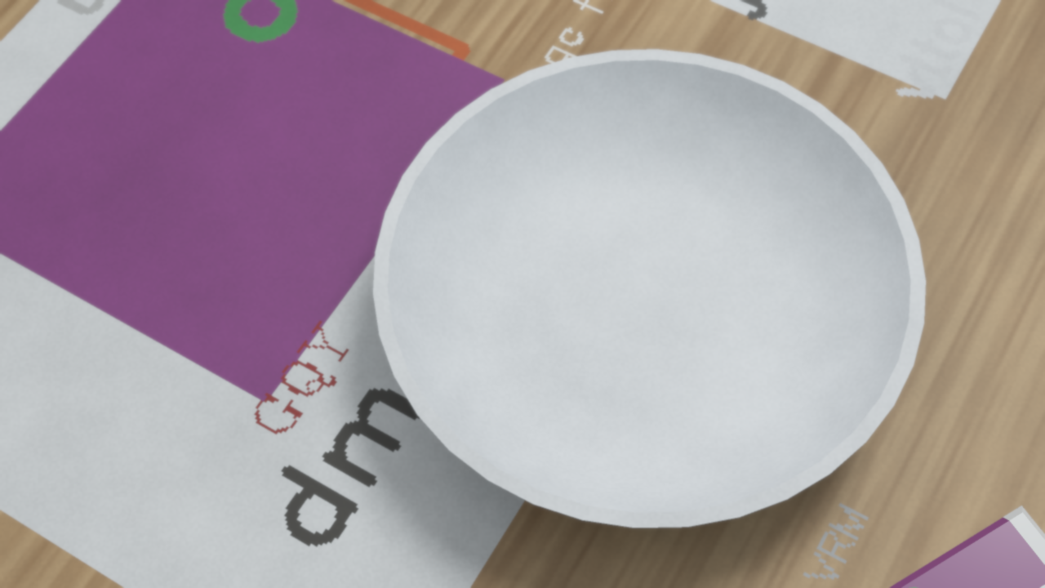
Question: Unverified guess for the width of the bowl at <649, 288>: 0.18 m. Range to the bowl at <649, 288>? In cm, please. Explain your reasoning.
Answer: Actual span ≈ 11.2 cm
Opposite edges: (373, 288), (925, 288)
Span in the image = 925 − 373 = 552 px
Focal length ≈ 1420 px
Distance from the camera = focal length × actual span ÷ span in the image = 1420 × 11.2 ÷ 552 = 28.8 cm
